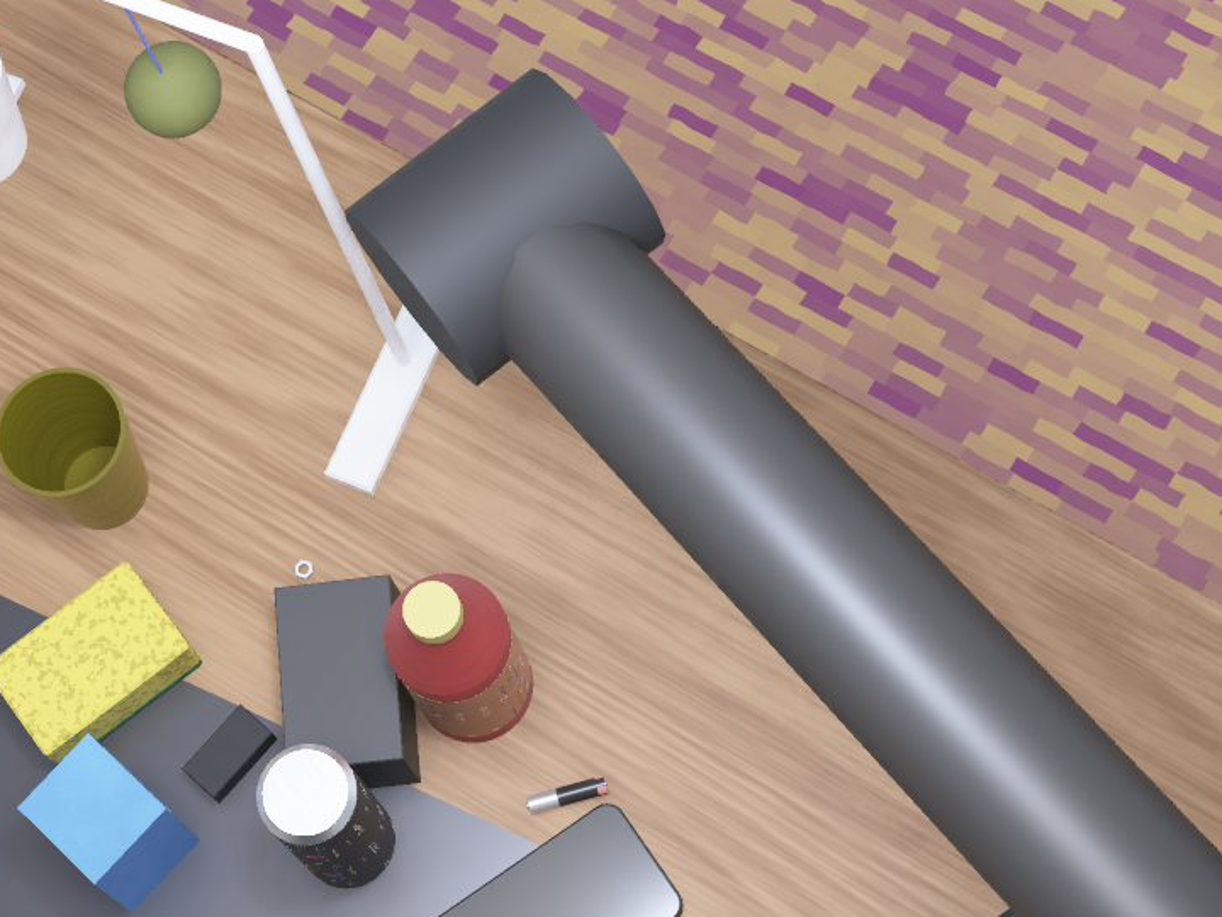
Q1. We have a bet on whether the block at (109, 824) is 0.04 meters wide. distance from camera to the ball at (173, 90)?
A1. Its depth is about 1.59 meters.

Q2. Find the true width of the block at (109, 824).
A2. Around 0.06 meters, I'd say.

